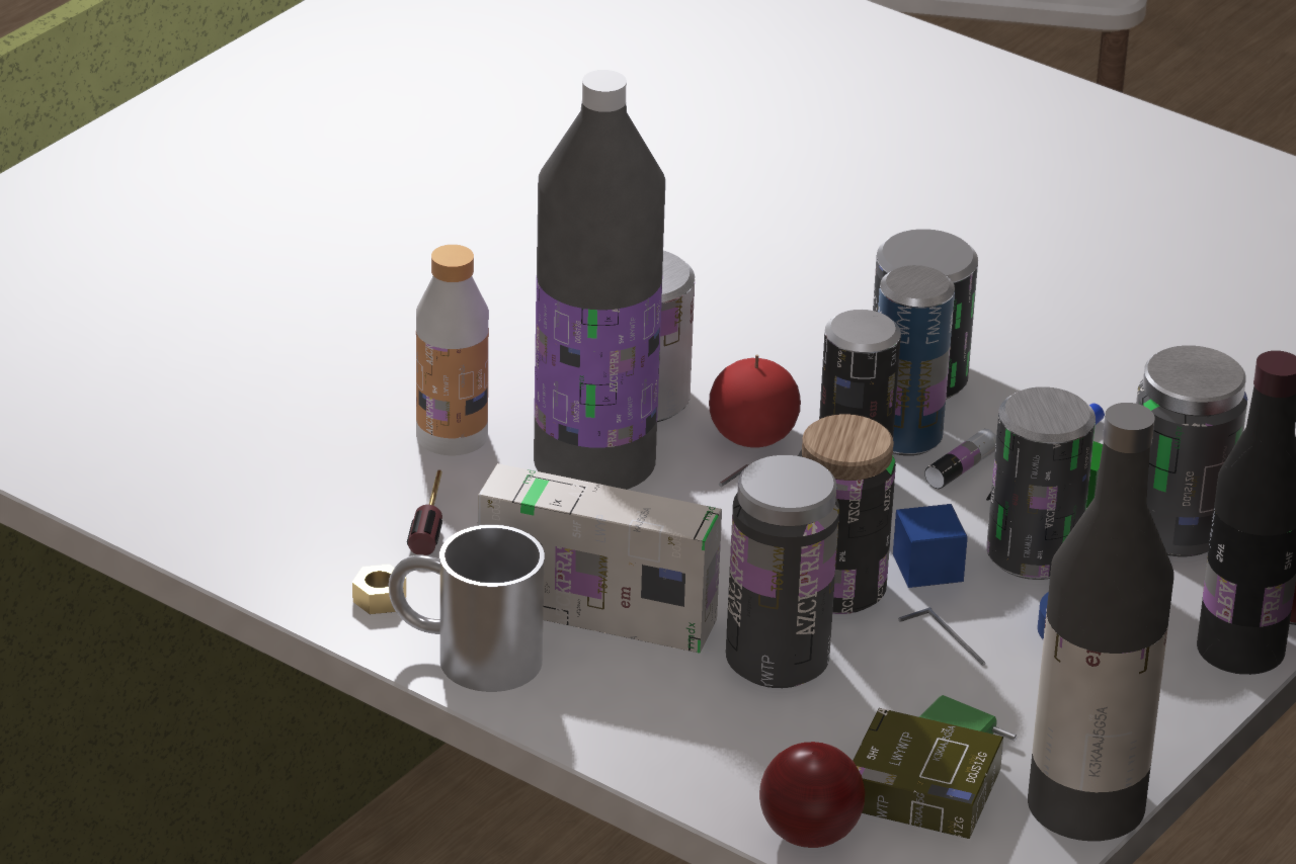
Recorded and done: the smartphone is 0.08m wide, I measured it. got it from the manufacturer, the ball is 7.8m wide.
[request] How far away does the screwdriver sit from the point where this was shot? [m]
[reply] 2.89m
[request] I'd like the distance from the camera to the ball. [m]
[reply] 2.6m
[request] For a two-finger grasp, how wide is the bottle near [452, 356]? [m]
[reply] 0.05m
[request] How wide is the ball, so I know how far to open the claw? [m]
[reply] Roughly 0.07m. The 7.8m figure must have the wrong number or unit.
